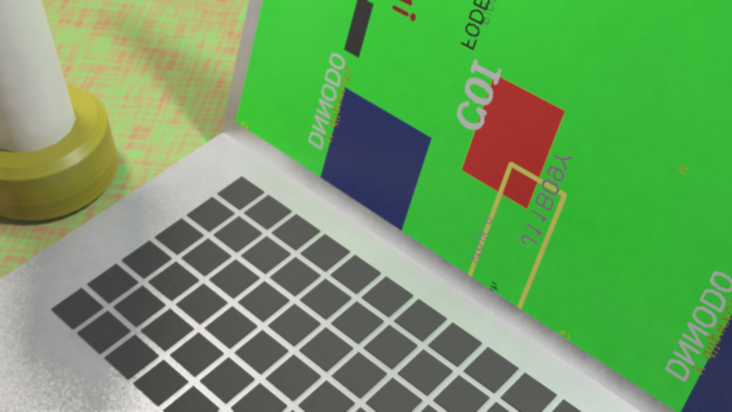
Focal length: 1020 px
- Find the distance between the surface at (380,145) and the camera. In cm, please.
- 45.5 centimeters
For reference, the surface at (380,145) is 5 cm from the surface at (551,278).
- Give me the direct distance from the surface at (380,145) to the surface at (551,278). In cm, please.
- 5 centimeters
